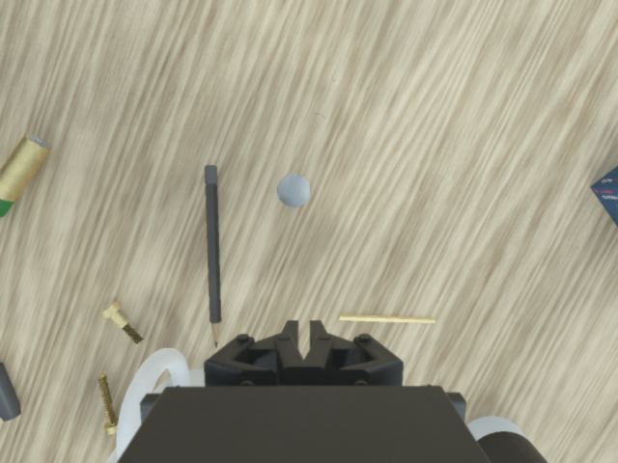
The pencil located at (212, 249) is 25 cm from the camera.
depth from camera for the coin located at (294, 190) roughly 25.1 cm
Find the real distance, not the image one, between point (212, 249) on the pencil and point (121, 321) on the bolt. roughly 8 cm
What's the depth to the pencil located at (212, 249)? 25 cm
